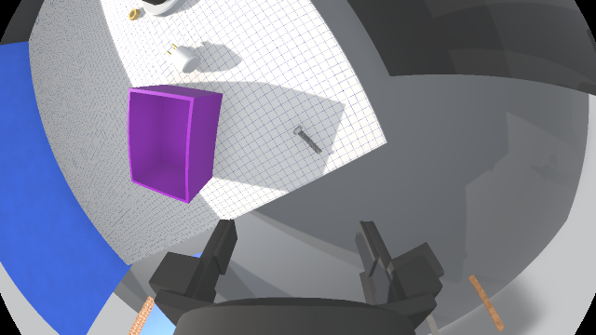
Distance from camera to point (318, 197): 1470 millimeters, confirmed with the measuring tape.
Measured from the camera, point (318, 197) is 1470 millimeters away.
